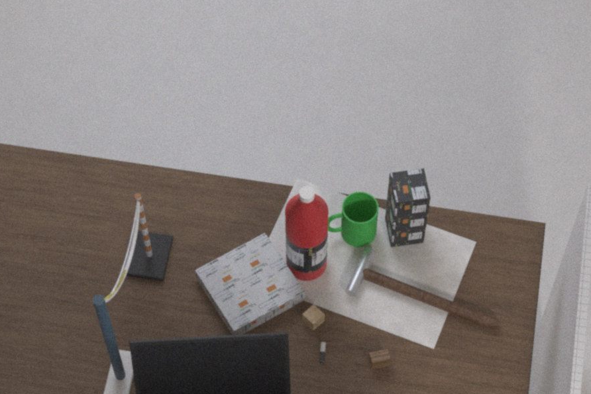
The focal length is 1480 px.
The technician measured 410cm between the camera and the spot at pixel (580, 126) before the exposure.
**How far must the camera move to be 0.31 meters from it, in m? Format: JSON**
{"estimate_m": 3.79}

